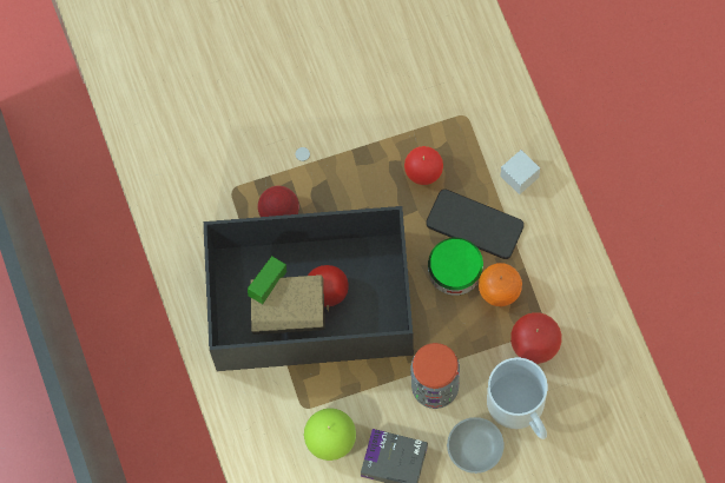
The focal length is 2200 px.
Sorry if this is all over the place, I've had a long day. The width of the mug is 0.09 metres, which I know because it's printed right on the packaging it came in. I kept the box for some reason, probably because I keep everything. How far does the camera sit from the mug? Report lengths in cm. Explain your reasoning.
Actual size ≈ 9.0 cm, as given
Edges: (487, 398), (545, 398)
Size in the image = 545 − 487 = 58 px
Distance = focal length × actual size / size in the image = 2200 × 9.0 / 58 = 341.4 cm
